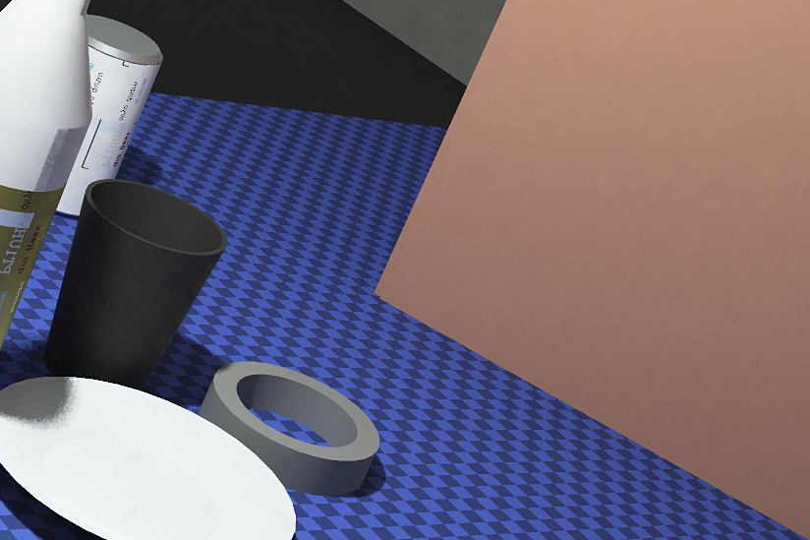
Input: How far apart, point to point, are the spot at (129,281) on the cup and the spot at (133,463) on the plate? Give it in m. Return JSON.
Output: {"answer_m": 0.1}
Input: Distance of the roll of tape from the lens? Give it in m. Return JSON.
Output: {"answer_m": 1.39}
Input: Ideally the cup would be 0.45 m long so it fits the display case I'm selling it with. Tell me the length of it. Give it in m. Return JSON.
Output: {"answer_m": 0.12}
